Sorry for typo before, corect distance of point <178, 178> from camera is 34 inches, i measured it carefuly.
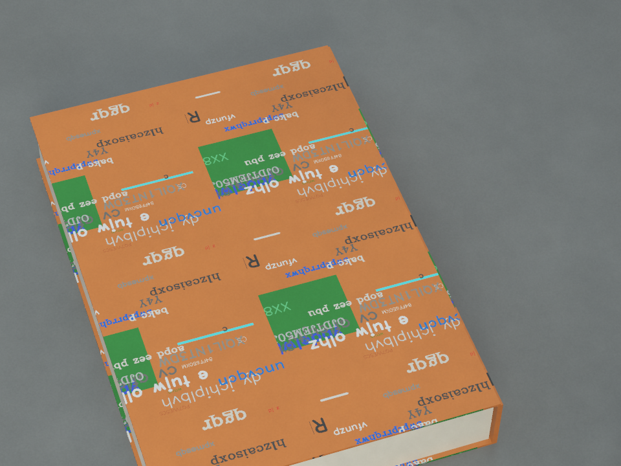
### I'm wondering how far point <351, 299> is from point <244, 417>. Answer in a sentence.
It comes to 3 inches.

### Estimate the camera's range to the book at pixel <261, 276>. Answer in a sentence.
It's 32.6 inches away.

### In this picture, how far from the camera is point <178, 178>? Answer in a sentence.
The depth is 34 inches.

